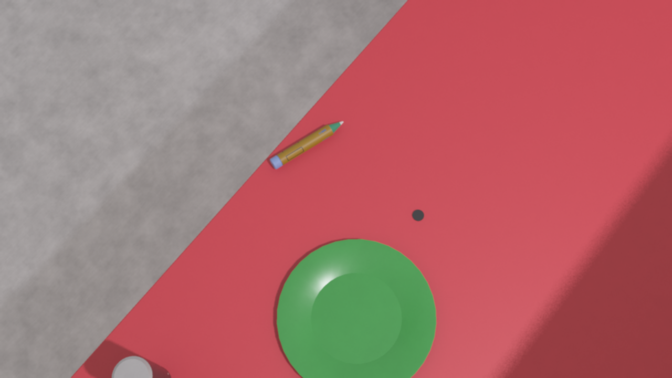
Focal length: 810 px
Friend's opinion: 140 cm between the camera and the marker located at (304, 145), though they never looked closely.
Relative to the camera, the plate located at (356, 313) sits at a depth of 120 cm.
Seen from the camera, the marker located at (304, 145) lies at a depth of 126 cm.
